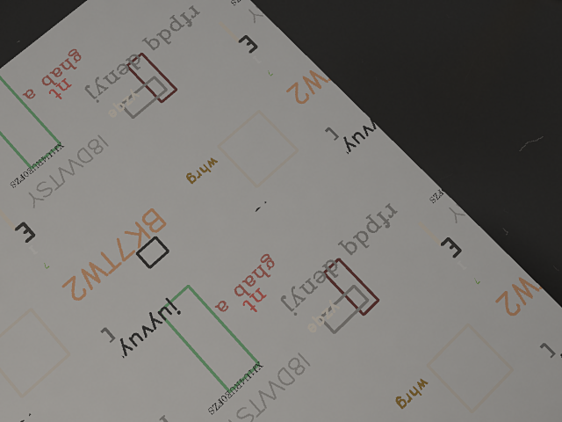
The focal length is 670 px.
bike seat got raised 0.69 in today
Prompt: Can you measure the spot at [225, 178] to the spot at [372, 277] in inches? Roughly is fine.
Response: Roughly 3 in

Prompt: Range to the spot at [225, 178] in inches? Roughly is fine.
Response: Roughly 12 in

